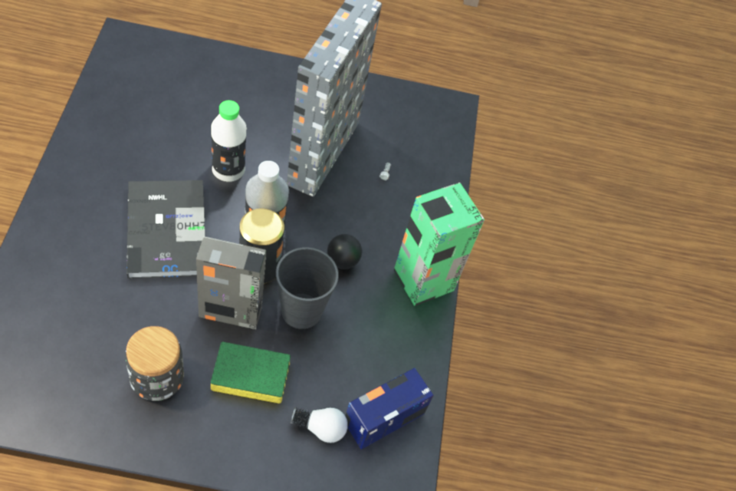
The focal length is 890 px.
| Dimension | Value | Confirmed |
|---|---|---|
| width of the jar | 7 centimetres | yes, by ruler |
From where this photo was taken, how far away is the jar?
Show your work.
Physical size = 7.0 cm (given)
Edge pixels: (127, 367), (182, 358)
Size in the image = √((182 - 127)² + (367 - 358)²) = 56 px
Distance from the camera = focal length × physical size / size in the image = 890 × 7.0 / 56 = 111.2 cm
